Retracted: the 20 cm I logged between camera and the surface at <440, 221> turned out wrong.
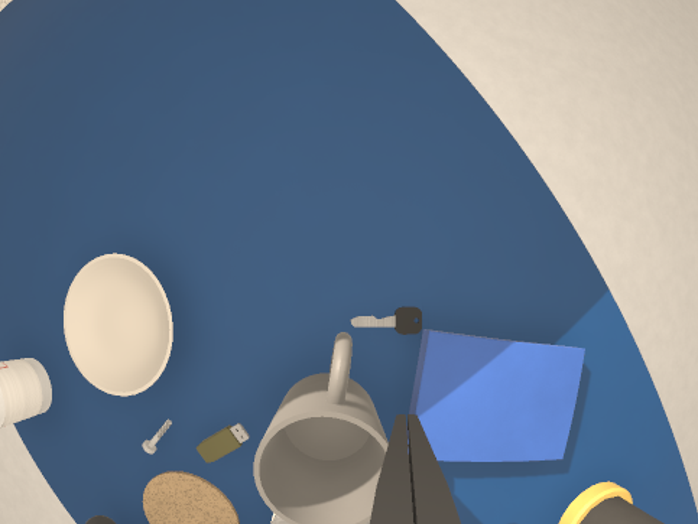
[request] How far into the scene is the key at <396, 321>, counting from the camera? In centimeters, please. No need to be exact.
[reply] Approximately 27 cm
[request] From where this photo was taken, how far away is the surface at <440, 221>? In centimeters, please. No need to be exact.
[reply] Approximately 29 cm
